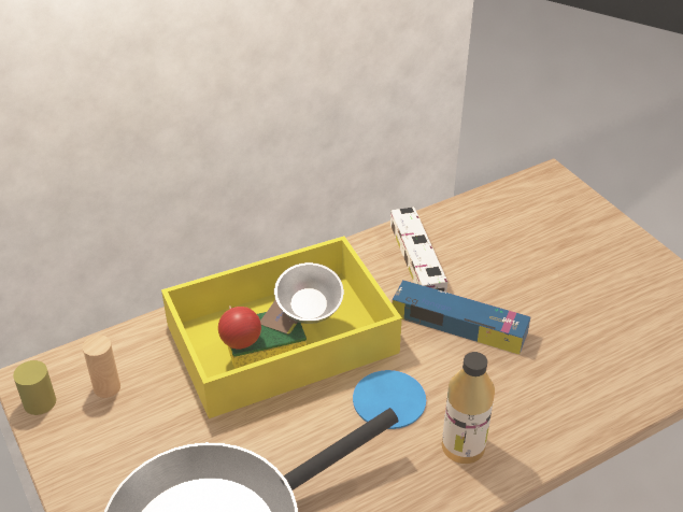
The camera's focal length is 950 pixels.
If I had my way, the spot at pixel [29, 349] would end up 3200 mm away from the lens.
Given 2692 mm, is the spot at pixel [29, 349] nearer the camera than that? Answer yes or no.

Yes.

